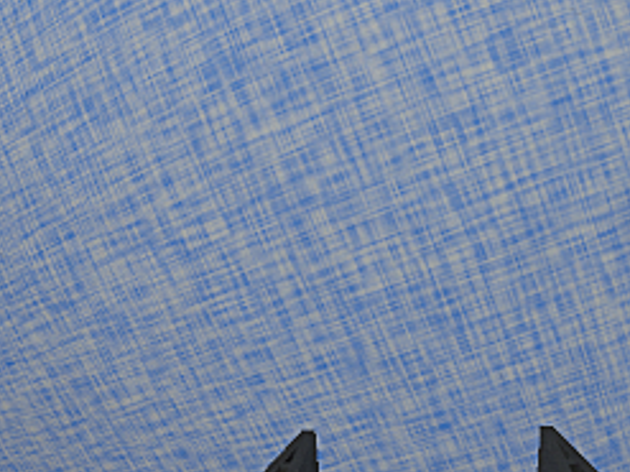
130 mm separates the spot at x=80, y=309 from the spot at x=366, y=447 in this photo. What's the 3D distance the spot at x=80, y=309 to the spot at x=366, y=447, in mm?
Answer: 130 mm
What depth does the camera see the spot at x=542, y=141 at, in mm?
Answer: Approx. 217 mm
